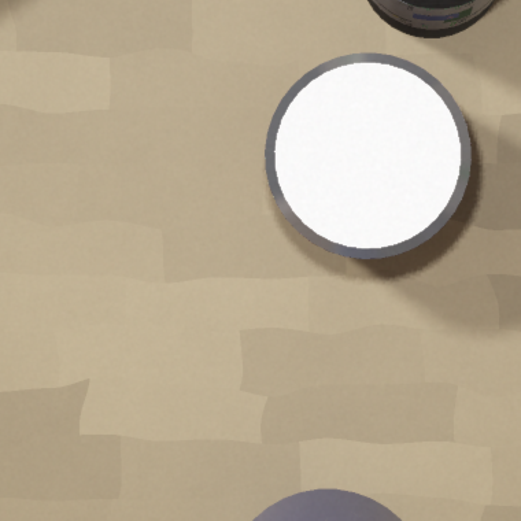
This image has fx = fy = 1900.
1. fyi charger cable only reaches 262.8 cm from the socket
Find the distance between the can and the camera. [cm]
about 67.5 cm
